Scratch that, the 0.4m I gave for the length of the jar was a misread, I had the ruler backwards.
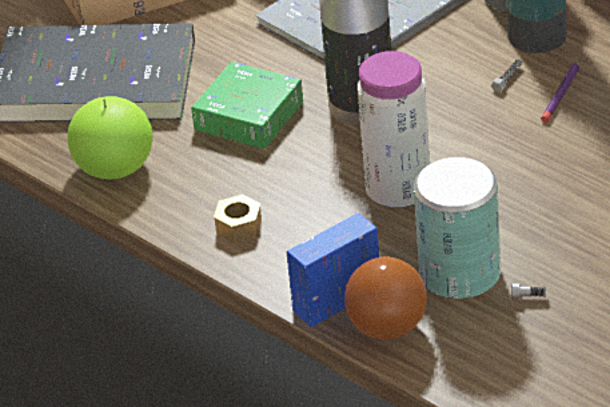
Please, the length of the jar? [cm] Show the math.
Distance ≈ 248.8 cm
Edges: (388, 51), (400, 207)
Apparent span = √((400 − 388)² + (207 − 51)²) = 156 px
Focal length ≈ 2700 px
Actual span = distance × apparent span ÷ focal length = 248.8 × 156 ÷ 2700 = 14.4 cm
